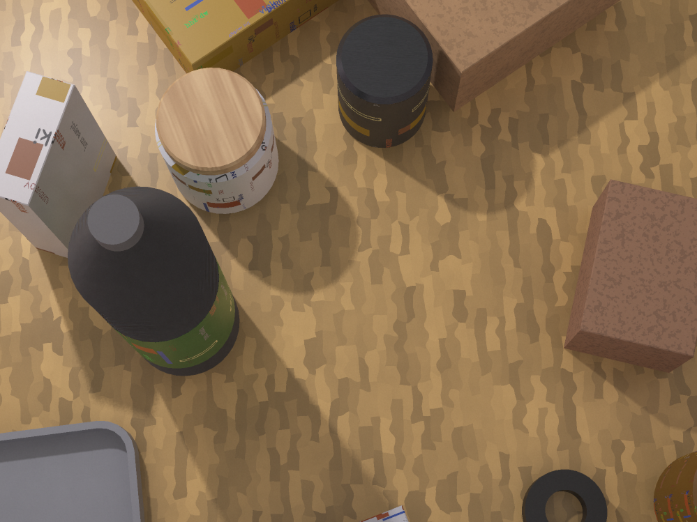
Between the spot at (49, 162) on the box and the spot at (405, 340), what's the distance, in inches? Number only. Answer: 12.5
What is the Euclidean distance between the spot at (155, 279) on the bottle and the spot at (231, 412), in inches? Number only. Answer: 10.5
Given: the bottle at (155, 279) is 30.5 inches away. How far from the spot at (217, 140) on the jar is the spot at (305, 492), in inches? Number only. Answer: 11.2
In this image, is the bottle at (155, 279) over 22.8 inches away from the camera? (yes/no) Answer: Yes.
